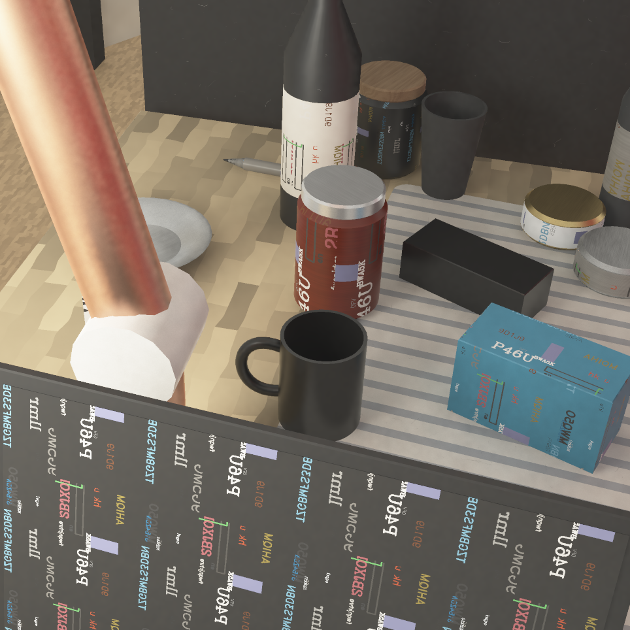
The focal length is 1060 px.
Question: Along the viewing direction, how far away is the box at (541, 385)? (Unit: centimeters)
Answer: 83.2 centimeters.

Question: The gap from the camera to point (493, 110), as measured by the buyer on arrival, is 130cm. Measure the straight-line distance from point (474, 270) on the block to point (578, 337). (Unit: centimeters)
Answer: 15.9 centimeters.

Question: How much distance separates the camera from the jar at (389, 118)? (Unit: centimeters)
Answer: 118.3 centimeters.

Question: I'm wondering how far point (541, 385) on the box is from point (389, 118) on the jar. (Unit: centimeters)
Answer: 44.5 centimeters.

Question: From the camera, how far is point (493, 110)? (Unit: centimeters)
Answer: 130 centimeters.

